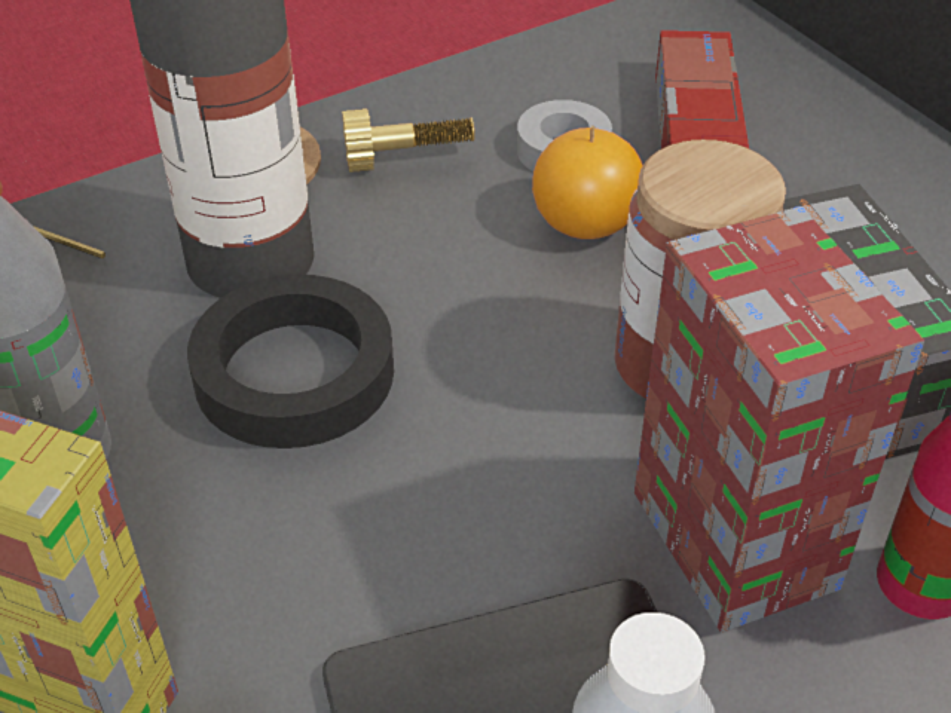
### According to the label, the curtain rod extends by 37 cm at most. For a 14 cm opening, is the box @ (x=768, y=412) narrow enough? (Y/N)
Y.

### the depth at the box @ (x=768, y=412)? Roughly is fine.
49 cm.

